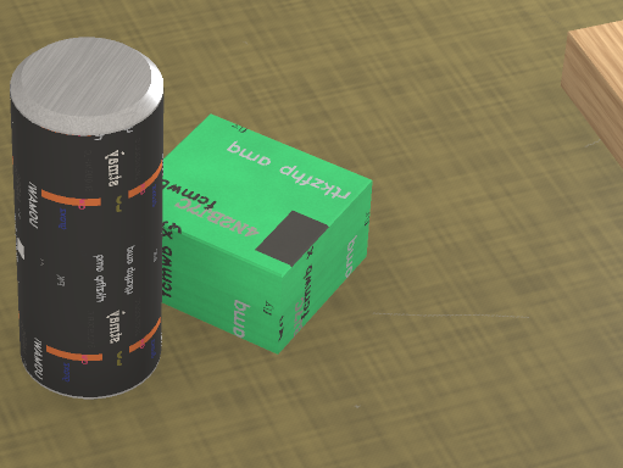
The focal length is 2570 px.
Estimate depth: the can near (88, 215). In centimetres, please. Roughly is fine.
89 cm
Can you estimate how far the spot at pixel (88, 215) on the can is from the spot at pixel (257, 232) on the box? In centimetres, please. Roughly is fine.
10 cm
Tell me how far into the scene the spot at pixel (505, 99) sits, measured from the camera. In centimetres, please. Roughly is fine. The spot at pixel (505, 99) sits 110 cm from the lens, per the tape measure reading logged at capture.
110 cm
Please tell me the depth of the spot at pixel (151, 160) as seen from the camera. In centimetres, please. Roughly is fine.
89 cm
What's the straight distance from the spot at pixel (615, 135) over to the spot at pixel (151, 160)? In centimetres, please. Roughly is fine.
25 cm
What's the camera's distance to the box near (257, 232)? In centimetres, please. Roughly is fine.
97 cm
